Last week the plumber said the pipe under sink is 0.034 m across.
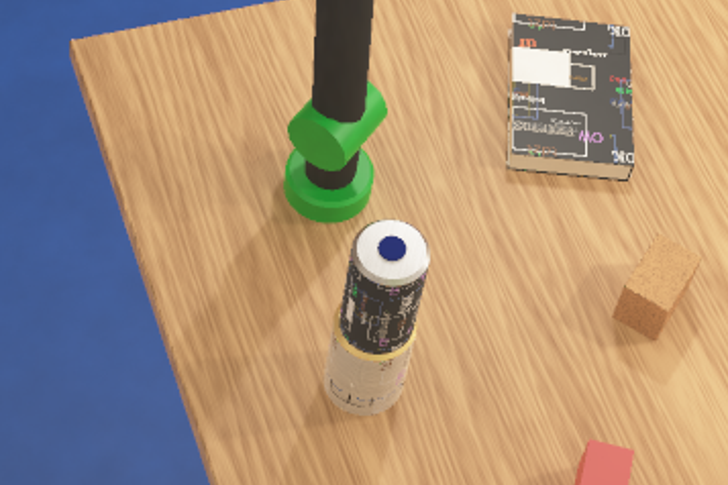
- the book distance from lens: 2 m.
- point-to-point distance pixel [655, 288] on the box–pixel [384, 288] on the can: 0.3 m.
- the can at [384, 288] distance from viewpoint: 1.5 m.
